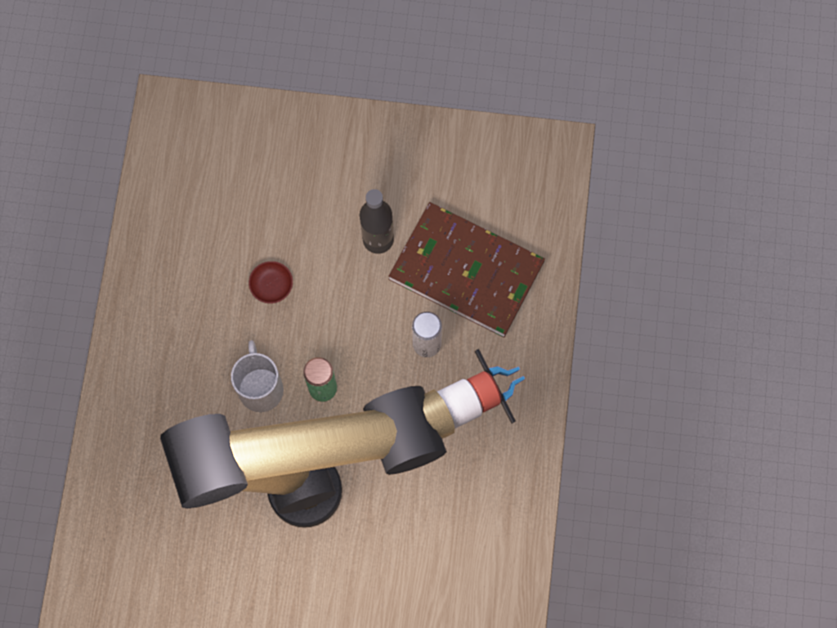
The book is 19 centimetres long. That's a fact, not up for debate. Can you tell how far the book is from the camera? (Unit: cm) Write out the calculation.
Real size = 19.0 cm (your figure)
Opposite edges: (408, 239), (525, 298)
Size in pixels = √((525 − 408)² + (298 − 239)²) = 131 px
Focal length ≈ 1580 px
Depth = focal length × real size / size in pixels = 1580 × 19.0 / 131 = 229.2 cm
